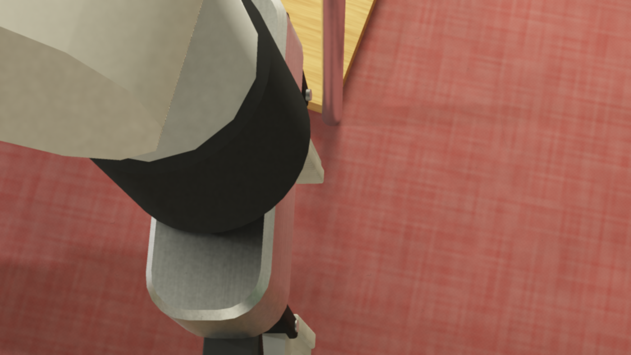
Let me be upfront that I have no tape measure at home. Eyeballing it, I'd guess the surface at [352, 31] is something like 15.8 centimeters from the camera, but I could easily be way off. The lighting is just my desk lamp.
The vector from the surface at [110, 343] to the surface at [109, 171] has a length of 55.3 centimeters.
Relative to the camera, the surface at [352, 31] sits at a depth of 91 centimeters.
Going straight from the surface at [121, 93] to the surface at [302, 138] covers 13.1 centimeters.
